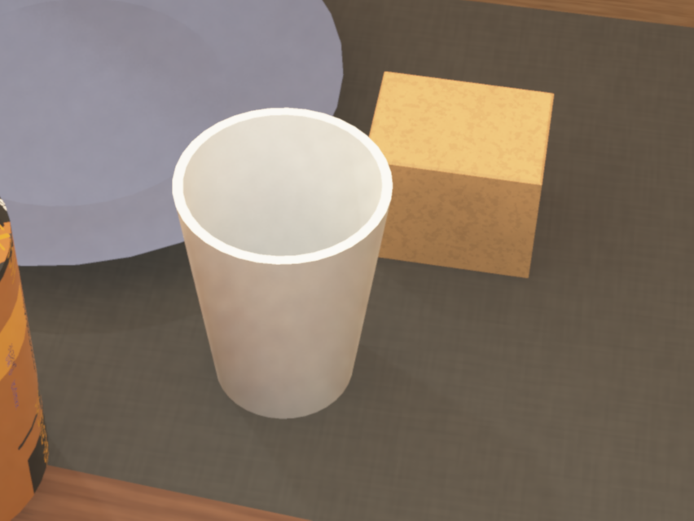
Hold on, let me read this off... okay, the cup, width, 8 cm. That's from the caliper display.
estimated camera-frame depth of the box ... 77 cm
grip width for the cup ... 8 cm
